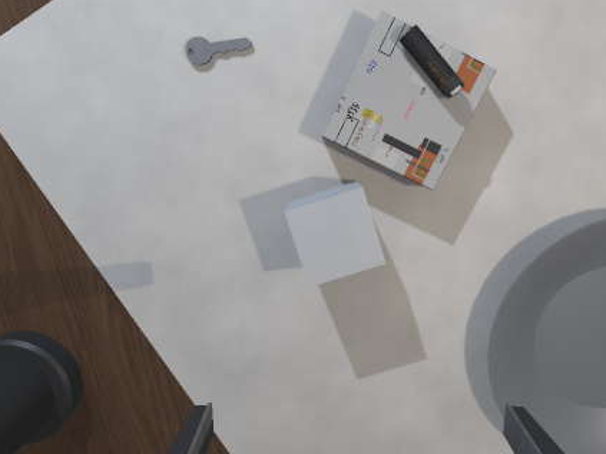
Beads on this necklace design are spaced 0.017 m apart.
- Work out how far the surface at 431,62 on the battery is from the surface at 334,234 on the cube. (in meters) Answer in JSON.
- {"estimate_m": 0.126}
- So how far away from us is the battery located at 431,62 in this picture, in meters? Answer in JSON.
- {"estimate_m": 0.29}
